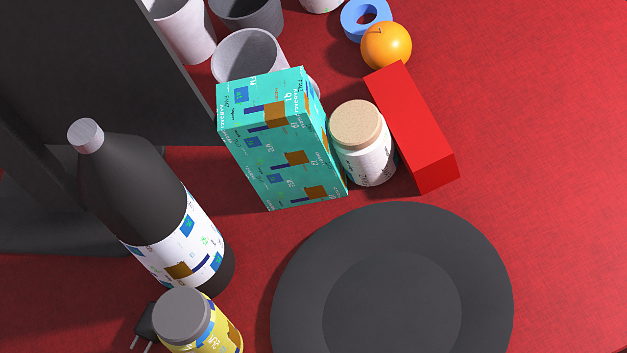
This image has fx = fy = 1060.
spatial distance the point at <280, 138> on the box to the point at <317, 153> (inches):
2
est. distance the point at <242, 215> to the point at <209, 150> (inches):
4.2
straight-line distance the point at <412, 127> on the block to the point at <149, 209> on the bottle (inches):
12.7
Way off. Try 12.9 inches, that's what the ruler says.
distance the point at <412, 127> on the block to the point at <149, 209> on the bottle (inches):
12.9
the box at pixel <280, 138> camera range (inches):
44.8
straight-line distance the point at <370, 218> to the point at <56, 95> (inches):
14.7
